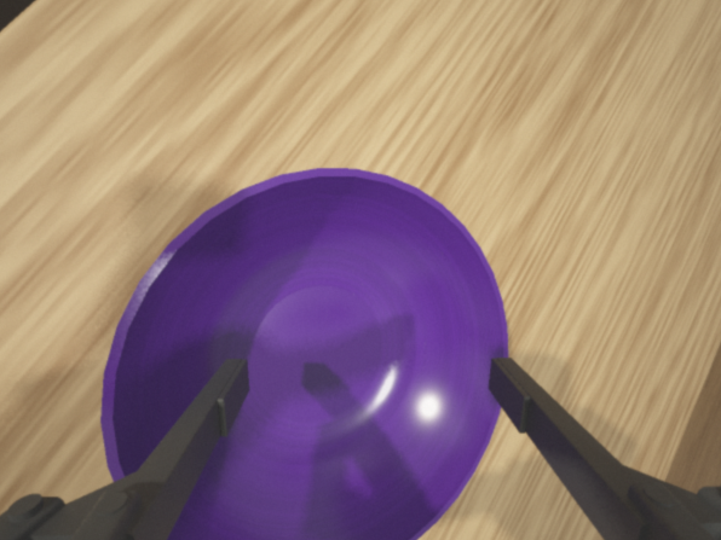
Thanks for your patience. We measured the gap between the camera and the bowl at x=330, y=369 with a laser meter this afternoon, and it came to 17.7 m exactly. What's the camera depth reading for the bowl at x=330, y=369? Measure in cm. 17.7 m can't be right. It looks like about 17.7cm.
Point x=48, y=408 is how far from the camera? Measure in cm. about 13.3cm
